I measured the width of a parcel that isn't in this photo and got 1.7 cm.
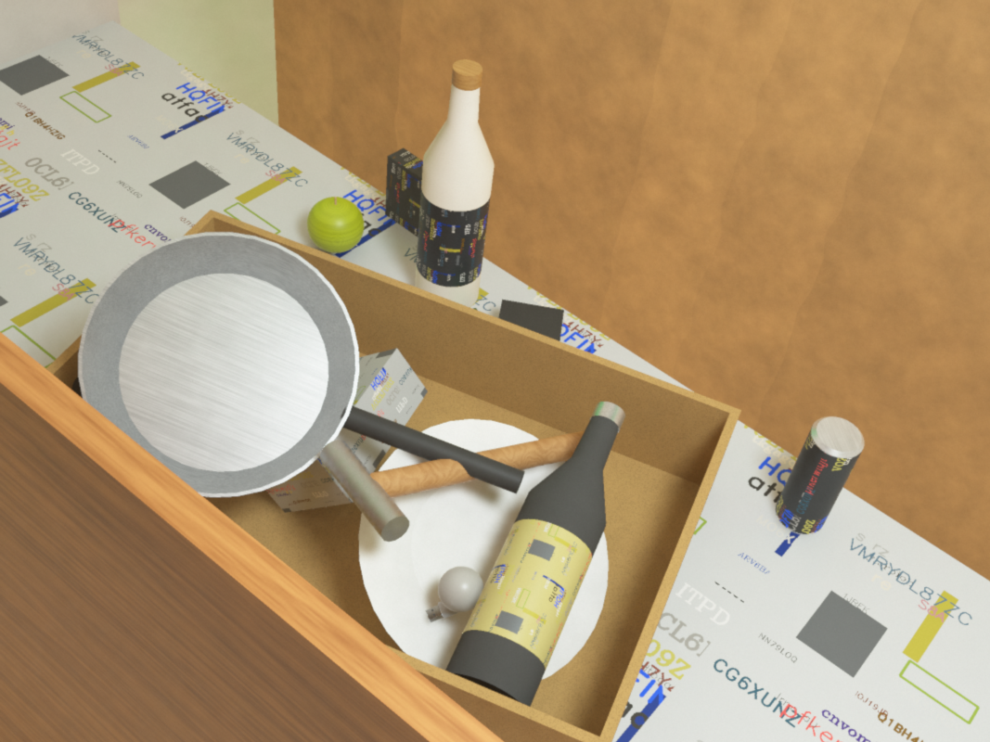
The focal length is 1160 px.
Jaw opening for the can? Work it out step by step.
Distance from the camera ≈ 115.2 cm
Edges: (795, 464), (842, 487)
Span in pixels = √((842 − 795)² + (487 − 464)²) = 52 px
Actual span = distance from the camera × span in pixels / focal length = 115.2 × 52 / 1160 = 5.2 cm
